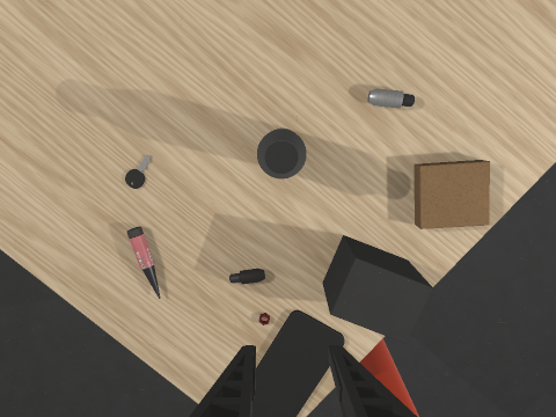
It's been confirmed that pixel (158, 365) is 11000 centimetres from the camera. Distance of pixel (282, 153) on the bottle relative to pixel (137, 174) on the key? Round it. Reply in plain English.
About 22 centimetres.
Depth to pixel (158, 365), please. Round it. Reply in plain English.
About 59 centimetres, going by the photo. Is 11000 centimetres a typo?
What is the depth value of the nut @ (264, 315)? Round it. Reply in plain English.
Close to 56 centimetres.
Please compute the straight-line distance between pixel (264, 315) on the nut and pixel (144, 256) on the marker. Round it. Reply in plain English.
Roughly 17 centimetres in a straight line.
